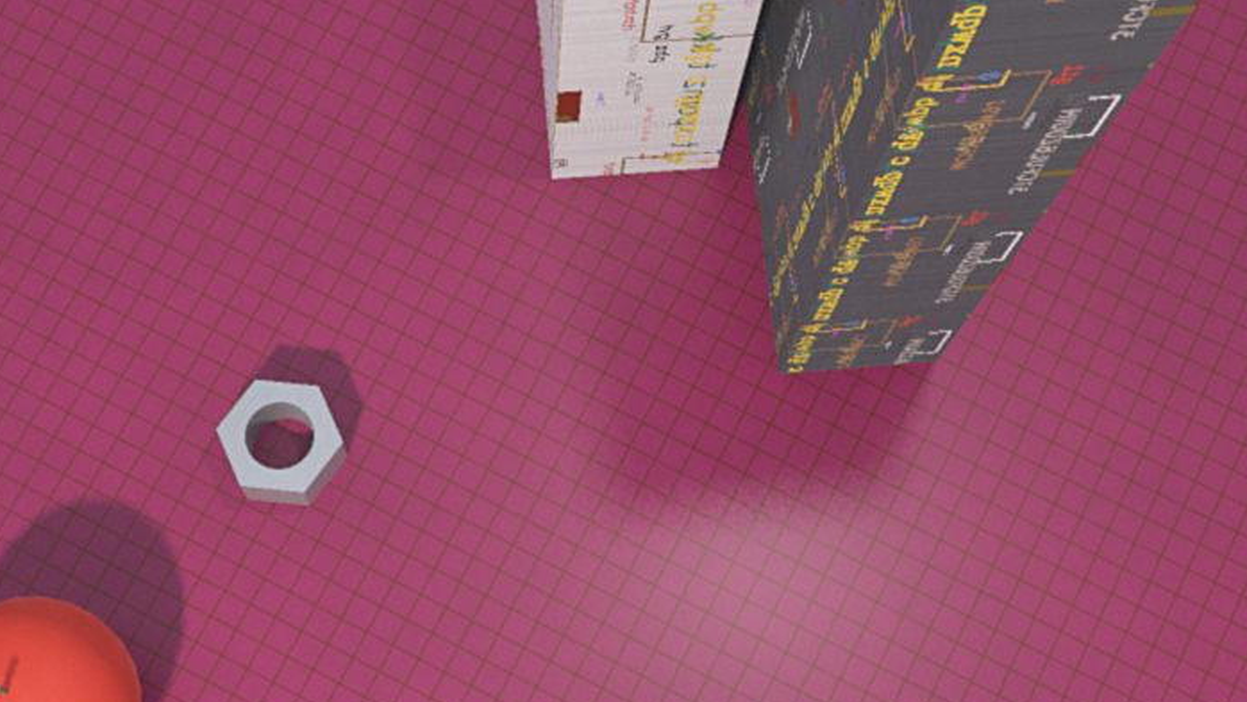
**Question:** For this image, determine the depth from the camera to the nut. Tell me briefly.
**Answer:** Looks like 66.7 centimeters.

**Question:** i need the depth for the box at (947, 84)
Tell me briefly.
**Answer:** Estimated at 45.8 centimeters.

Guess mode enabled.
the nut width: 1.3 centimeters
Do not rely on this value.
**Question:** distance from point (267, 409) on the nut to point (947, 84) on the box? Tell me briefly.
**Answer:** About 29 centimeters.

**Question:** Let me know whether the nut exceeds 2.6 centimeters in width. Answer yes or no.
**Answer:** yes

